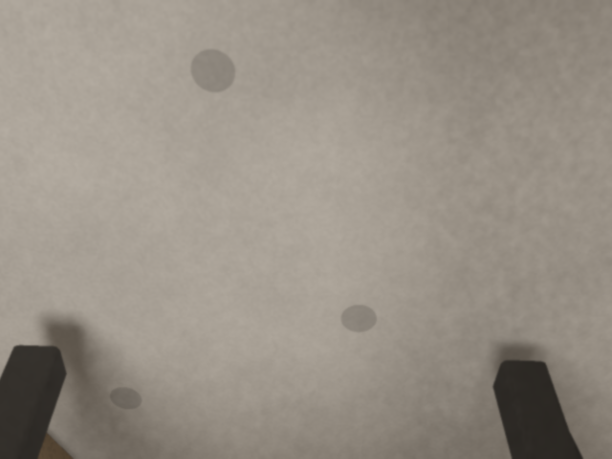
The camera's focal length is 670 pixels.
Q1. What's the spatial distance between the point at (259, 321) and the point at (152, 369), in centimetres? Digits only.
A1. 2.9

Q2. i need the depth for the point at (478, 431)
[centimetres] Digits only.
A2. 15.5

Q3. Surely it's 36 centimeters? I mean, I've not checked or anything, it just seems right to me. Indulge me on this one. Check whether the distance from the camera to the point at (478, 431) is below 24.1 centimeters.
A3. Yes.

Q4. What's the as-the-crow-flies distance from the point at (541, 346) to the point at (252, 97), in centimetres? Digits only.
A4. 7.9

